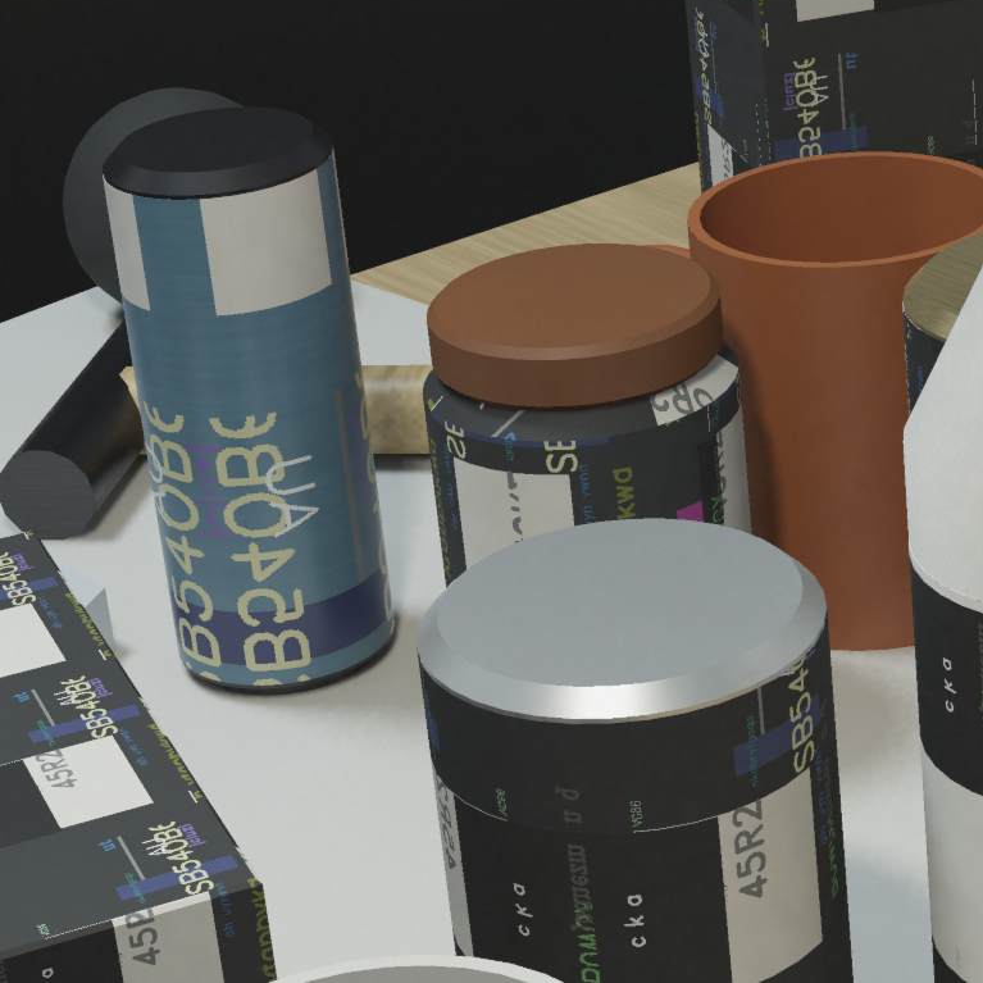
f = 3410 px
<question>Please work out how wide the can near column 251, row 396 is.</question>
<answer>52 mm</answer>
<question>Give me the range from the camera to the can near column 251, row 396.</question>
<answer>786 mm</answer>
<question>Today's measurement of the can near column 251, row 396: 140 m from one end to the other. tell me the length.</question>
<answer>140 m can't be right. It looks like about 140 mm.</answer>
